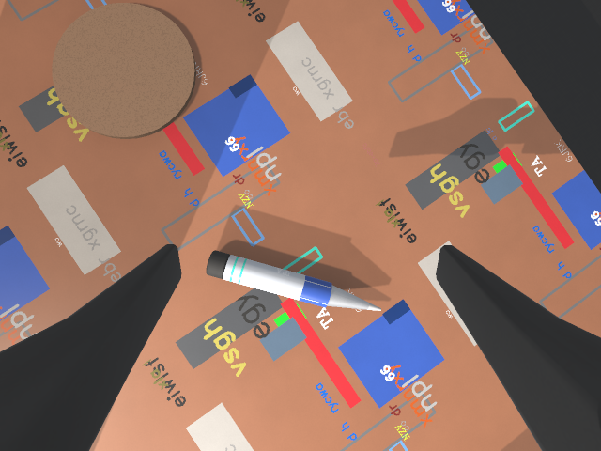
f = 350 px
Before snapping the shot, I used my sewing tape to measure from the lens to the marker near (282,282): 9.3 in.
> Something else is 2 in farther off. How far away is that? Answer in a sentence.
Going by the figure you gave, it's 11.3 in.
